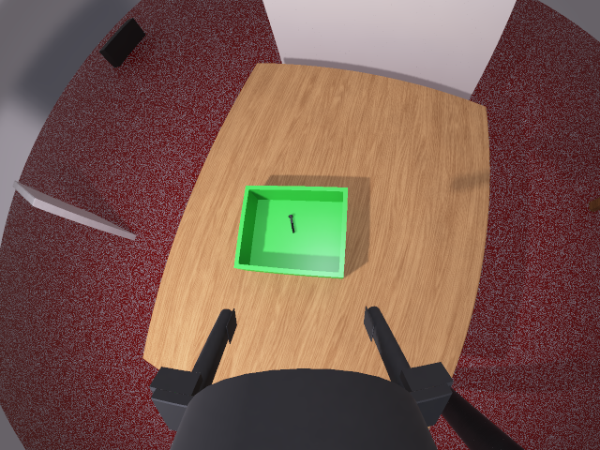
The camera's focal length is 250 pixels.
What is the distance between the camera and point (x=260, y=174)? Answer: around 440 millimetres
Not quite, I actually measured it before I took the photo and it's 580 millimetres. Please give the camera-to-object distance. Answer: 580 millimetres
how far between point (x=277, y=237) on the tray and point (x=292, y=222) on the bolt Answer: around 43 millimetres
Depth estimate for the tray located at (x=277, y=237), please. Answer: around 531 millimetres
